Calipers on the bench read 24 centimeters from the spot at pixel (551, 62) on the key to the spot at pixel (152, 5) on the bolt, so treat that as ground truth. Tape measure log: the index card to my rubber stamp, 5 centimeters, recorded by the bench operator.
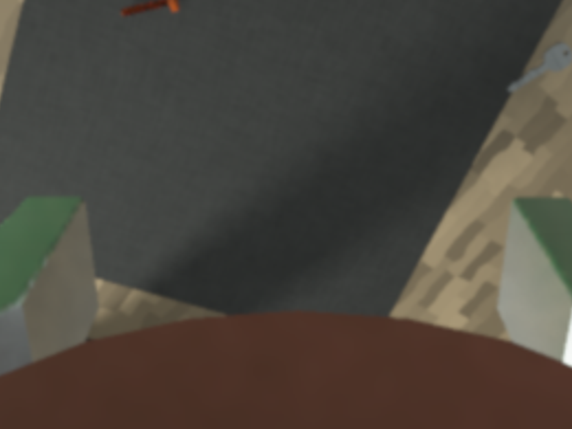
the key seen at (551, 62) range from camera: 38 centimeters.
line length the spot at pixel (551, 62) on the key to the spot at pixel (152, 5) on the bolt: 24 centimeters.
